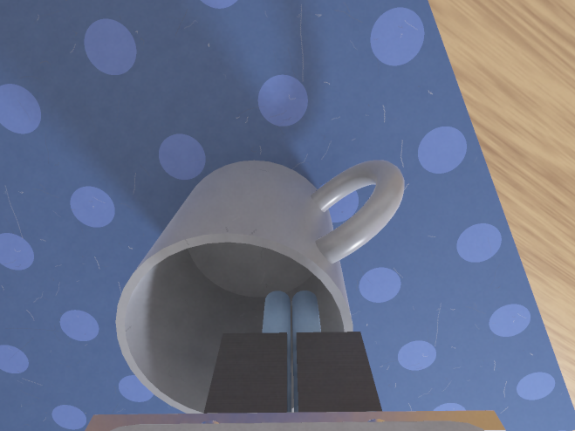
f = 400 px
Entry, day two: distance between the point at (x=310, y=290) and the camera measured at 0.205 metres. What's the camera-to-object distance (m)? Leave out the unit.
0.205
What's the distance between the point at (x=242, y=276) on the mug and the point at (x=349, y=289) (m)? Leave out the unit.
0.06
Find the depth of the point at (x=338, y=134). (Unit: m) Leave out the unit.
0.189
